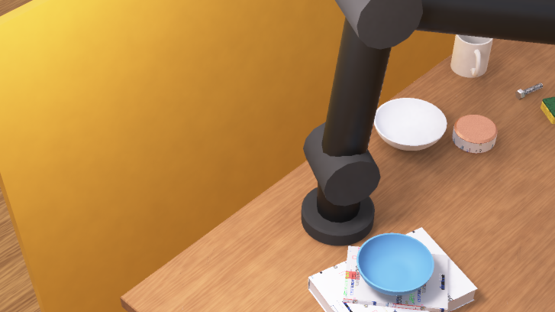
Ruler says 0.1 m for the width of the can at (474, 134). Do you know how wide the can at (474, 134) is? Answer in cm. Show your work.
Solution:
Actual size ≈ 10.0 cm (as stated)
No estimate is needed, so the answer is 10.0 cm.
